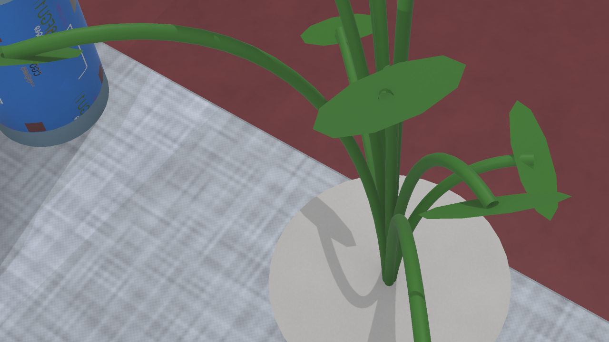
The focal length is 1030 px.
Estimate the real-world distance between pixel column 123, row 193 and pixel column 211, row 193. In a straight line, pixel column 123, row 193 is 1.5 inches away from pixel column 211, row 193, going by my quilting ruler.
1.5 inches

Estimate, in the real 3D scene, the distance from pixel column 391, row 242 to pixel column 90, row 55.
7.8 inches

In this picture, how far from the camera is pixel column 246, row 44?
8.3 inches

